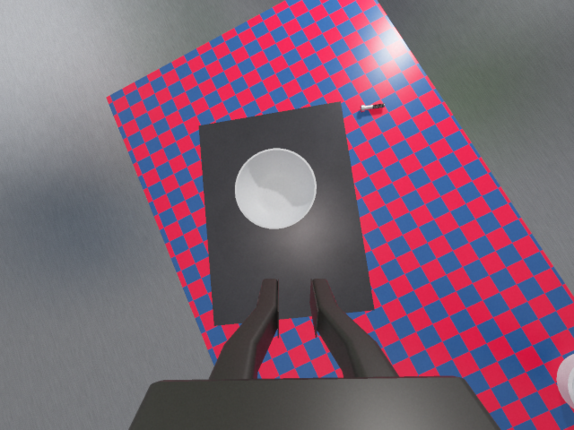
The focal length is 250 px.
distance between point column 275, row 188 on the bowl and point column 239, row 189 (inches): 3
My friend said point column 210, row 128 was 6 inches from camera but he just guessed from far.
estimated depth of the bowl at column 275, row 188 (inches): 18
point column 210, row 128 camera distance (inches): 20
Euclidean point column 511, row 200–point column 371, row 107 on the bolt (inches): 48
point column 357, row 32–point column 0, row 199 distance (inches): 86
